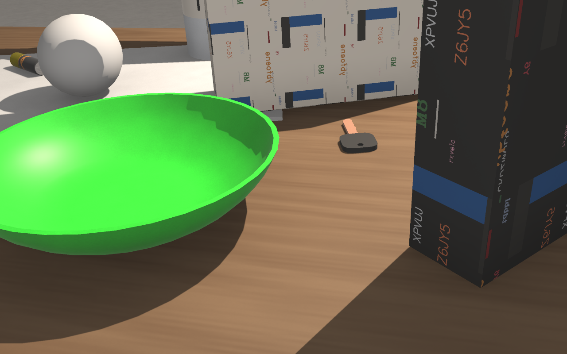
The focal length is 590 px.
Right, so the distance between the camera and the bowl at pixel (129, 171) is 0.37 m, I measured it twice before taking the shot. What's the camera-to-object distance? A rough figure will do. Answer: 0.37 m.
